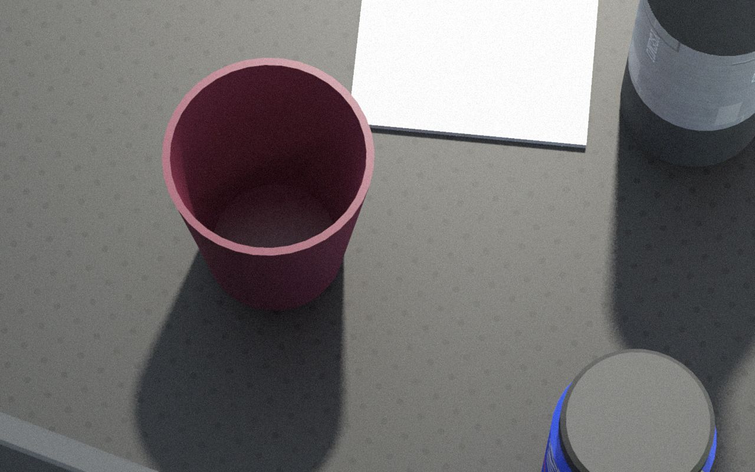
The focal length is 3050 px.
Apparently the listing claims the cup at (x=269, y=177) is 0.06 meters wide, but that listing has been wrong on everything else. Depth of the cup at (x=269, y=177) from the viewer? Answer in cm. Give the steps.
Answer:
Physical span ~ 7.9 cm
Edges: (187, 227), (369, 127)
Apparent span = sqrt((369 - 187)**2 + (227 - 127)**2) = 208 px
Depth = focal length * physical span / apparent span = 3050 * 7.9 / 208 = 115.8 cm
